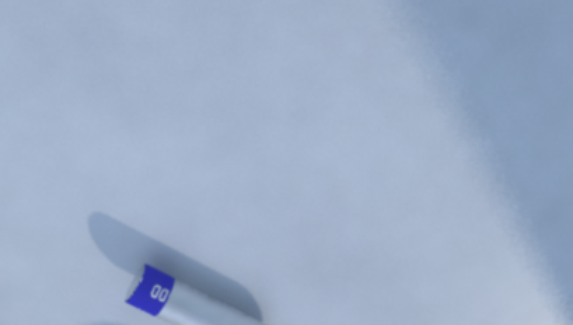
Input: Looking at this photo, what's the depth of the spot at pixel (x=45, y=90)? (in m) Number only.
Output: 0.195
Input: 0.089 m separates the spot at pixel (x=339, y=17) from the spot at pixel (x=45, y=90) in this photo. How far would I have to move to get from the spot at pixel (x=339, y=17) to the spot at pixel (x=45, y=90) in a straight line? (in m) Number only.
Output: 0.089
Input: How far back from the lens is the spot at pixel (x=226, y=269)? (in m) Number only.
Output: 0.228
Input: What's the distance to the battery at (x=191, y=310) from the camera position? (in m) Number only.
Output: 0.221
